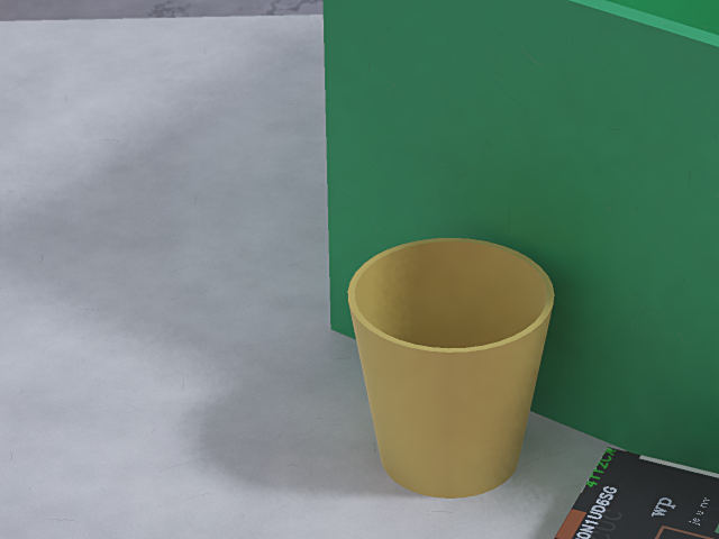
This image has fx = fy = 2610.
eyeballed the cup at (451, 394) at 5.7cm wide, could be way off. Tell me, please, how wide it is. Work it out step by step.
Distance from the camera ≈ 114.8 cm
Edge pixels: (365, 384), (543, 348)
Span in pixels = √((543 − 365)² + (384 − 348)²) = 182 px
Real span = distance from the camera × span in pixels / focal length = 114.8 × 182 / 2610 = 8.0 cm
